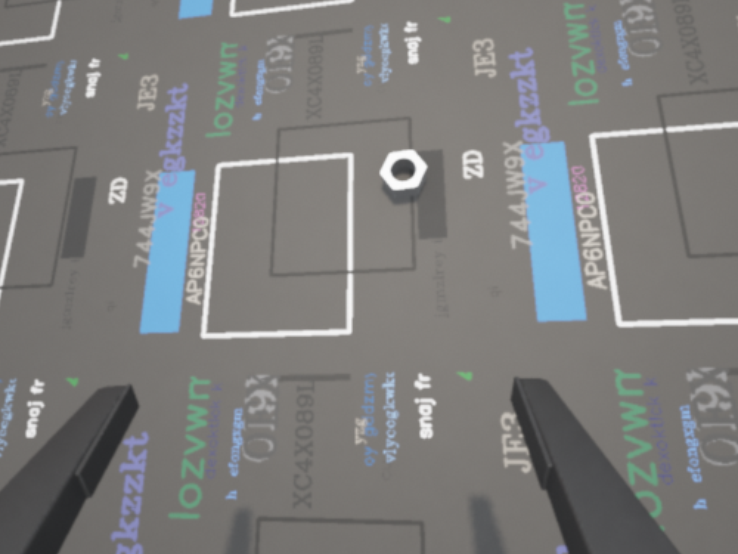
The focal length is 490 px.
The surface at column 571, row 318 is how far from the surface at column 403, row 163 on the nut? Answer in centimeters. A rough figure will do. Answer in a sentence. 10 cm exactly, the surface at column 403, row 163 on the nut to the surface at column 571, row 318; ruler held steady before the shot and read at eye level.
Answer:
I get 10 cm.
